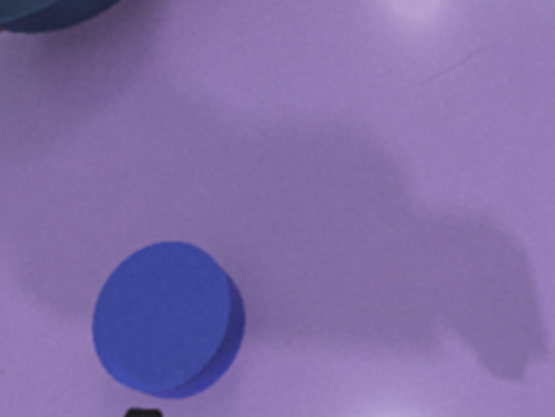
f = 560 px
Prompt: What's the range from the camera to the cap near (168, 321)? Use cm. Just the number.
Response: 17

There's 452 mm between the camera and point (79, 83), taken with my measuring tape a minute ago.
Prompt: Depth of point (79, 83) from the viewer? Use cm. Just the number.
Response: 45.2

